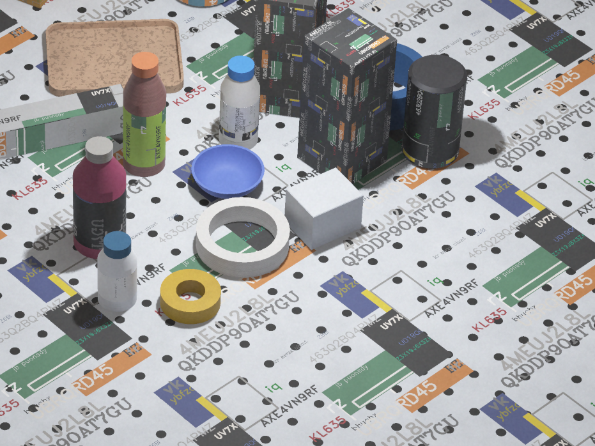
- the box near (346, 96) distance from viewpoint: 3.33 metres
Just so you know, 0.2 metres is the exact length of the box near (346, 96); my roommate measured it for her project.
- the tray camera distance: 3.91 metres
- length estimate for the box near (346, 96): 0.2 metres
